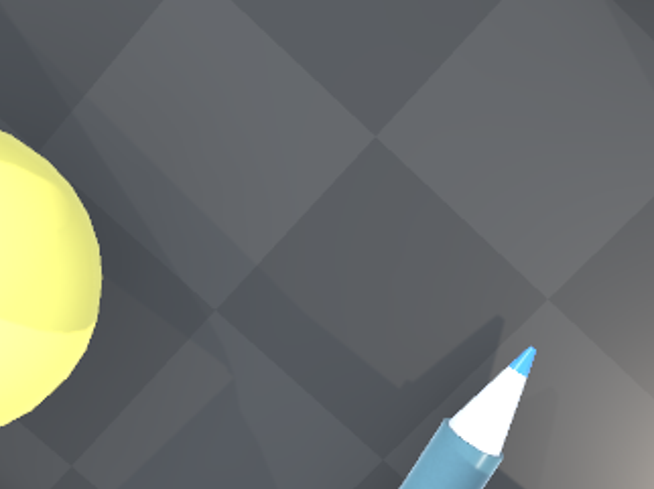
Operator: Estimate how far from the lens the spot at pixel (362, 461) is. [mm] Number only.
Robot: 184
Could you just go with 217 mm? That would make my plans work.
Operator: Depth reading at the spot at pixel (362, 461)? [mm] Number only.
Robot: 184
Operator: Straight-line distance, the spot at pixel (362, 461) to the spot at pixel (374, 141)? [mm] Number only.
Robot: 68
